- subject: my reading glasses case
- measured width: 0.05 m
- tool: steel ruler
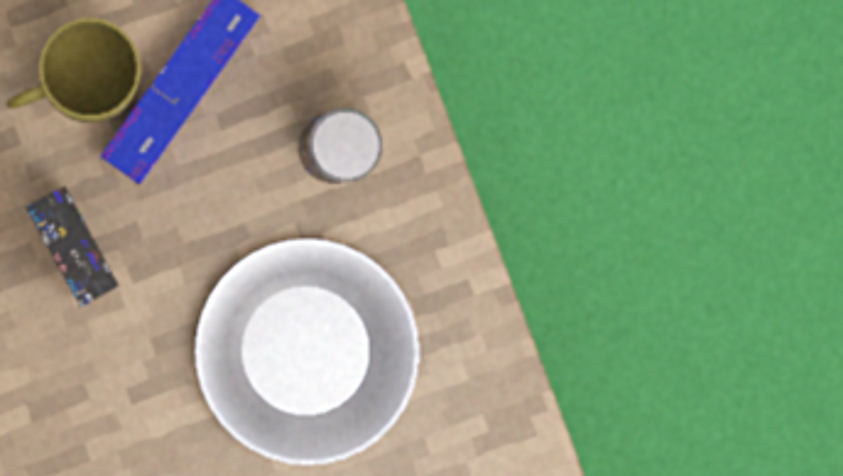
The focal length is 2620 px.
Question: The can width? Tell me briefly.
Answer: Looks like 0.07 m.

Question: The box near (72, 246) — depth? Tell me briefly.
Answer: Close to 2.27 m.

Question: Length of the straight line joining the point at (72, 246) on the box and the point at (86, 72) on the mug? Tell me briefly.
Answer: Somewhere around 0.23 m.

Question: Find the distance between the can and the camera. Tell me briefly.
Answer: Maybe 2.33 m.

